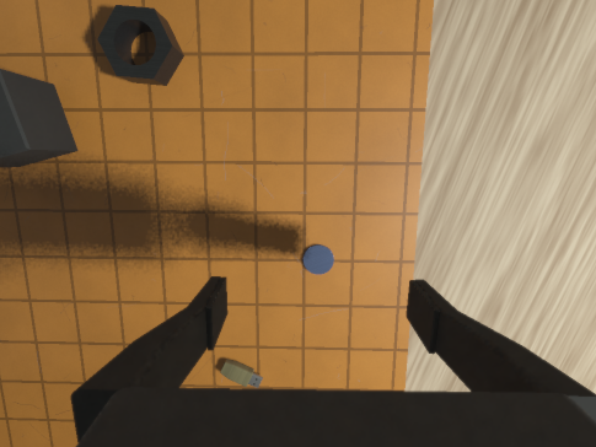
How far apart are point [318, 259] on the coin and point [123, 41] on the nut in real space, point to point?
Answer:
Around 15.5 cm
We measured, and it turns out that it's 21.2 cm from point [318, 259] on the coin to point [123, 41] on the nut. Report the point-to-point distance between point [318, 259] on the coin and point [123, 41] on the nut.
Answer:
21.2 cm
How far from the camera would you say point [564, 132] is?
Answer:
Around 26.3 cm
